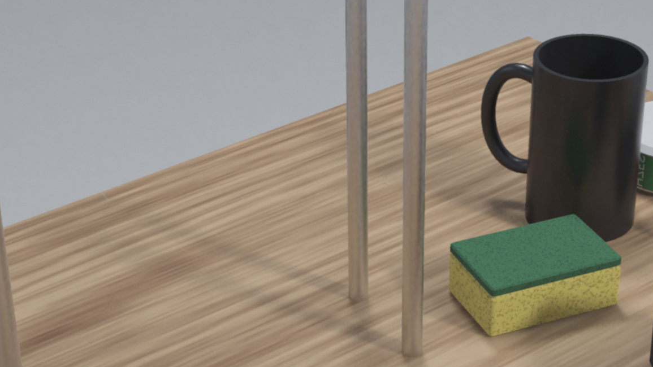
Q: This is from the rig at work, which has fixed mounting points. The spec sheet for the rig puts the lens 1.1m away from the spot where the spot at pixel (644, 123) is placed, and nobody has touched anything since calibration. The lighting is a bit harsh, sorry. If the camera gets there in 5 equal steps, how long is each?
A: It works out to 0.22m.
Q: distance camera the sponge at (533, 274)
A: 0.934m.
